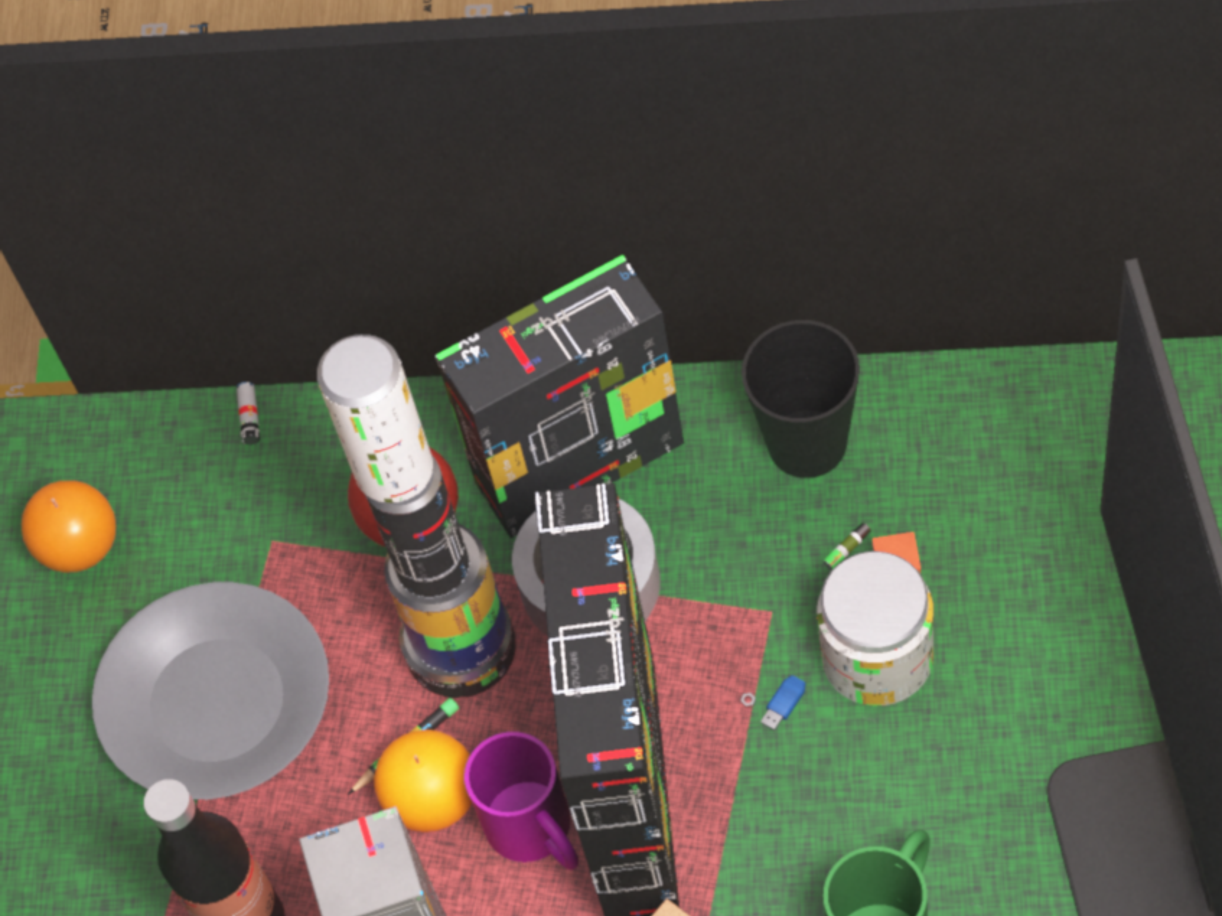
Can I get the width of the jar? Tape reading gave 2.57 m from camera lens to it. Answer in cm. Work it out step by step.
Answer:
Depth = 257.0 cm (from the question)
Endpoints: (818, 628), (932, 628)
Size in the image = 932 - 818 = 114 px
Focal length ≈ 2860 px
Real size = depth × size in the image / focal length = 257.0 × 114 / 2860 = 10.2 cm
